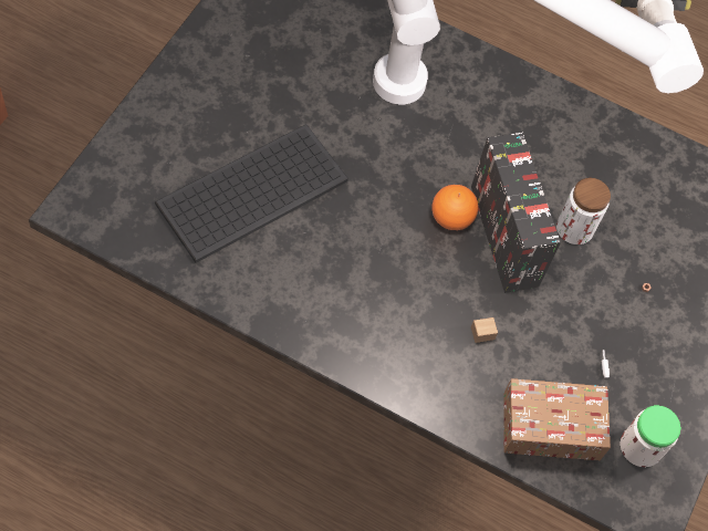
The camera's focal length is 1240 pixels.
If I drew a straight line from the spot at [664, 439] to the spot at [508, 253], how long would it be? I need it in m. About 0.38m.
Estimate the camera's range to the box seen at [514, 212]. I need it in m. The camera is 1.94m from the box seen at [514, 212].
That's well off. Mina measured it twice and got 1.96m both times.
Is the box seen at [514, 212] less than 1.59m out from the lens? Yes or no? no
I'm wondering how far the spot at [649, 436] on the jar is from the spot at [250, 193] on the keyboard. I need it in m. Straight line: 0.76m.
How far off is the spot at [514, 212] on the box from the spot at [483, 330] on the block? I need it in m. 0.2m
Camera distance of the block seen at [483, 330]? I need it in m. 2m.
